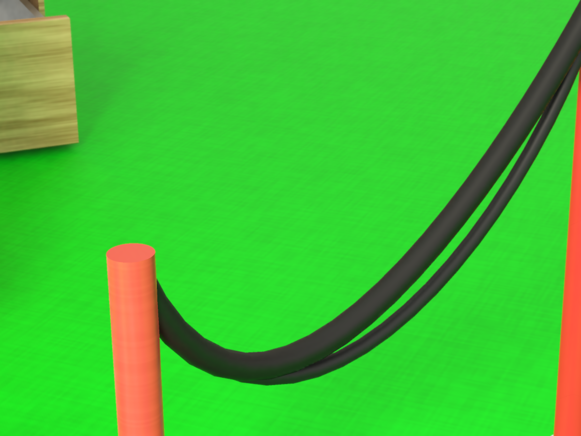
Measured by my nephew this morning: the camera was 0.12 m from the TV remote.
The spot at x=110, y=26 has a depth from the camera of 1.731 m.
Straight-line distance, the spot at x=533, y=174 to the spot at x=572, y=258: 0.534 m.
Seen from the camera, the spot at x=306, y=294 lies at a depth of 0.982 m.
